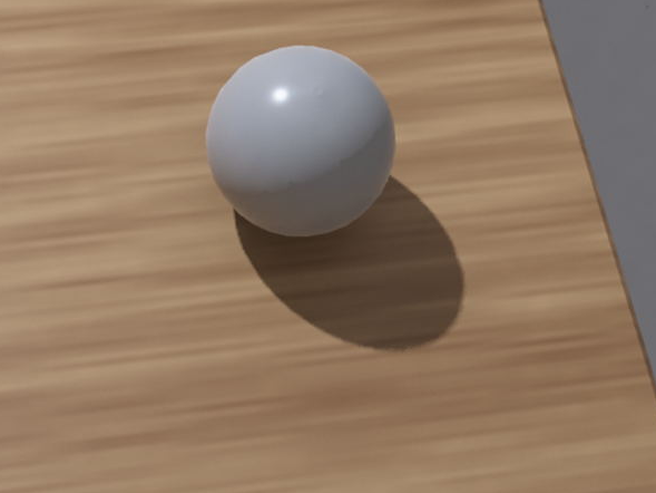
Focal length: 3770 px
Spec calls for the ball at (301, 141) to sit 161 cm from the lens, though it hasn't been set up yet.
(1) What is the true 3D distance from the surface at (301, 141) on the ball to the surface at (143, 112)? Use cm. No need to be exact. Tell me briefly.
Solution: Looks like 6 cm.
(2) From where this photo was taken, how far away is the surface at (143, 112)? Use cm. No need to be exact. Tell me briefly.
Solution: Depth: 87 cm.
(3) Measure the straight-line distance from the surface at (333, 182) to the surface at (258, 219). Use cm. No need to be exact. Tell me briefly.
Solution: Just about 2 cm.
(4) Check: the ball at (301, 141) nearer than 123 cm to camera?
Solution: yes
